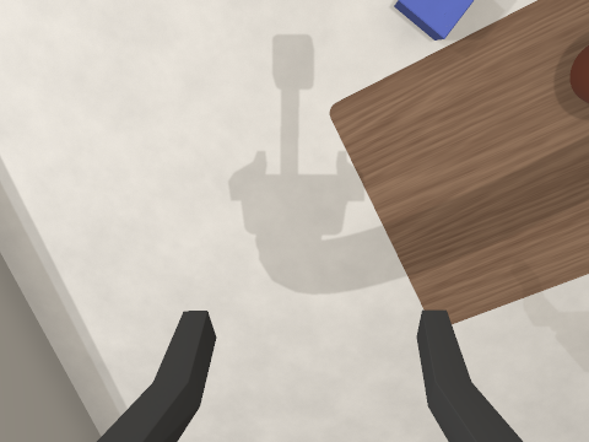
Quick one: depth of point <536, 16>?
359 millimetres
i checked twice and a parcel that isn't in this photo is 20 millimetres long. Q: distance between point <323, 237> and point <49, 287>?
326 millimetres
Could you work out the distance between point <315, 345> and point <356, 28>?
346 millimetres
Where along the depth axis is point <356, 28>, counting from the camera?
383 millimetres
